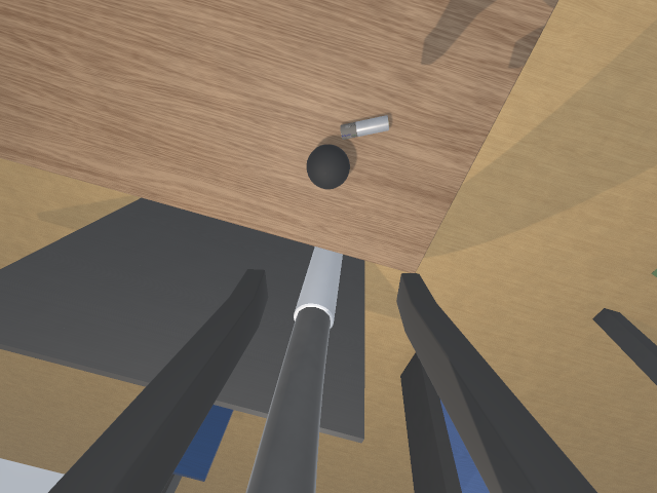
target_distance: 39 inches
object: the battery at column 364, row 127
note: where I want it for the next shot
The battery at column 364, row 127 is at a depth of 16 inches.
